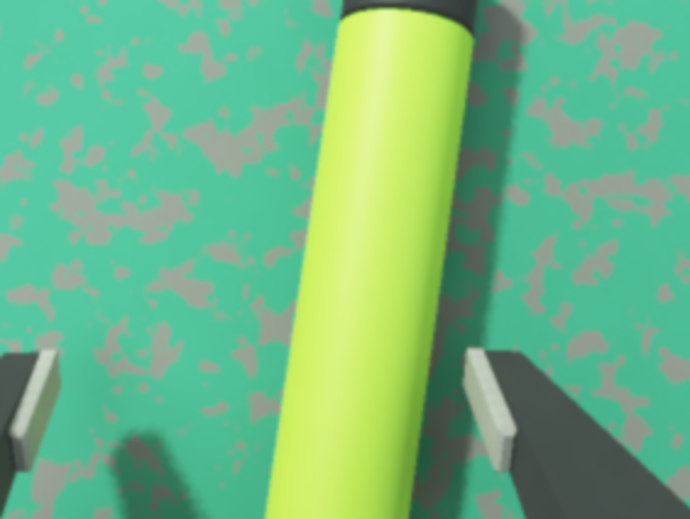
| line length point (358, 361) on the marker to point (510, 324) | 1 in. |
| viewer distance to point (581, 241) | 5 in. |
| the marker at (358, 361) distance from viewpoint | 4 in. |
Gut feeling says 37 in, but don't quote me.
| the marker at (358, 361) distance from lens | 4 in. |
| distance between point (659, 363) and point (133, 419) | 3 in. |
